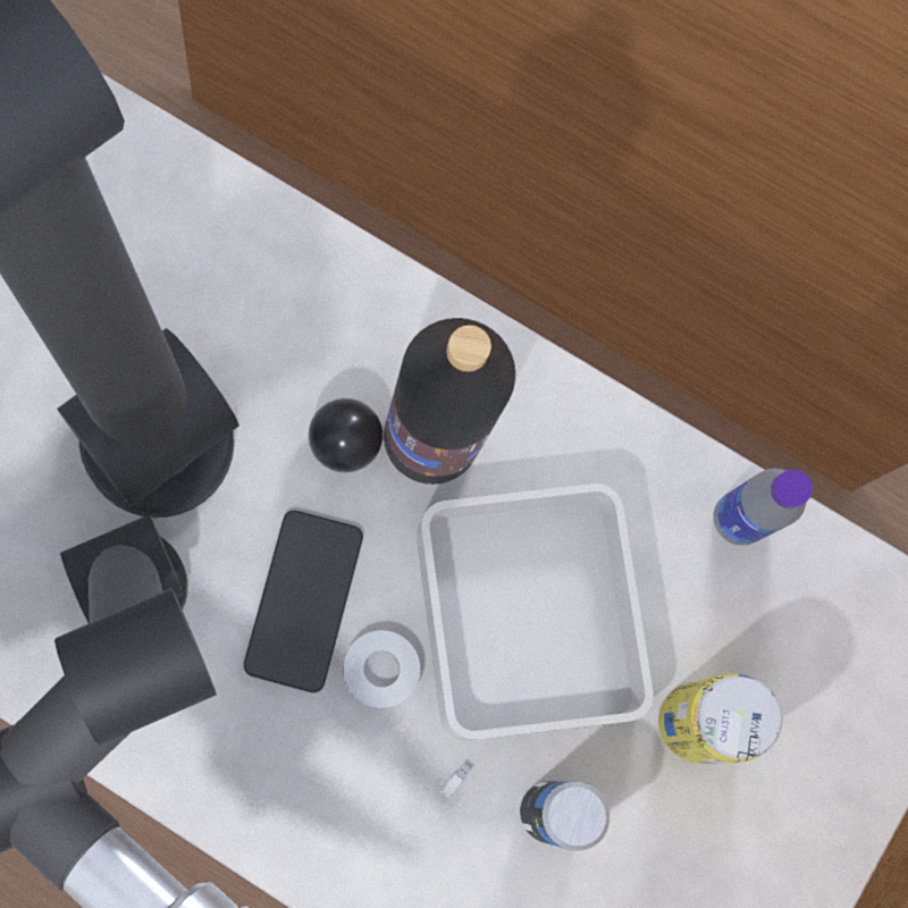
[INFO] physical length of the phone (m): 0.15
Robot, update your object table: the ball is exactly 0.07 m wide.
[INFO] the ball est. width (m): 0.07
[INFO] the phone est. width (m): 0.08
